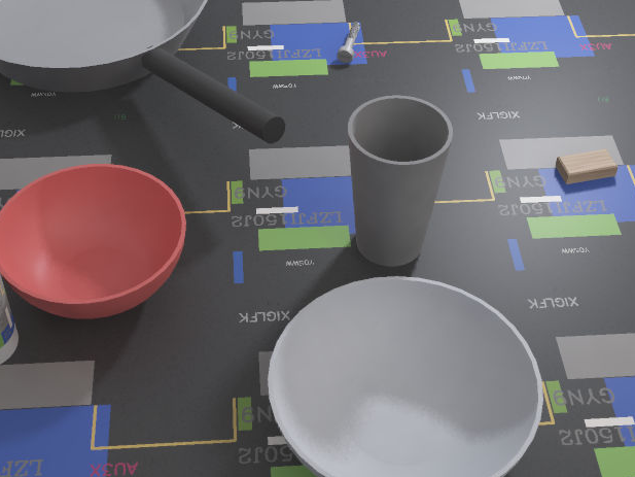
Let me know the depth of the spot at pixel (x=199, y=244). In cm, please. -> ~82.1 cm
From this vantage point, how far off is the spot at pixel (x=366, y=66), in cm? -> ~97.5 cm
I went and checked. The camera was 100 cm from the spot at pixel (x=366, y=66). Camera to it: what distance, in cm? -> 100 cm
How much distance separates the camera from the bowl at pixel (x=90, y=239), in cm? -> ~83.6 cm
